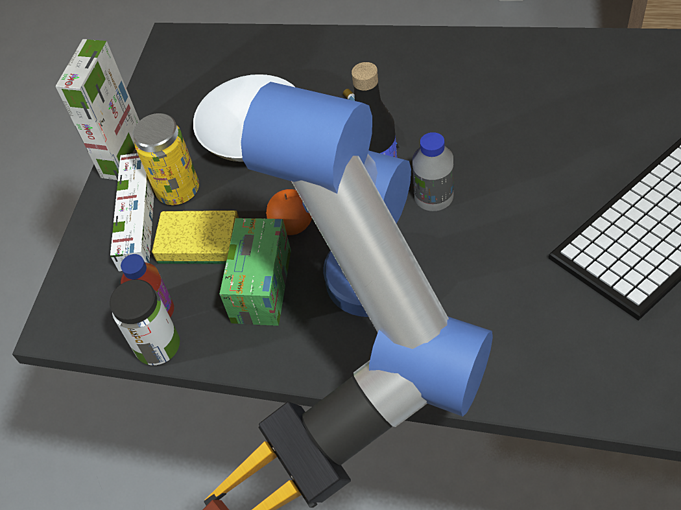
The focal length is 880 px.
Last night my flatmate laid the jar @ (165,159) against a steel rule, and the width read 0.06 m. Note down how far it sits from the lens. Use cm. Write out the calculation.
Real size ≈ 6.0 cm, as given
Opposite edges: (144, 167), (187, 150)
Apparent size = sqrt((187 - 144)^2 + (167 - 150)^2) = 46 px
Depth = focal length * real size / apparent size = 880 * 6.0 / 46 = 114.8 cm
